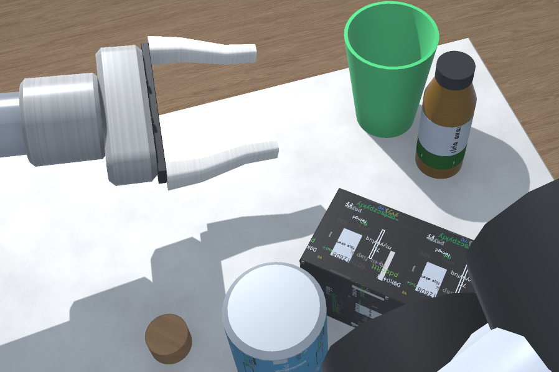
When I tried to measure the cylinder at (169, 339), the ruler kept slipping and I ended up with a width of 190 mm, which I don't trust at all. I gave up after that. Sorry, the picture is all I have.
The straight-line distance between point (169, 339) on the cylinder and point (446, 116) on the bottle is 275 mm.
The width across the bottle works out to 42 mm.
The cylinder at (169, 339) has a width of 32 mm.
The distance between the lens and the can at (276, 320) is 466 mm.
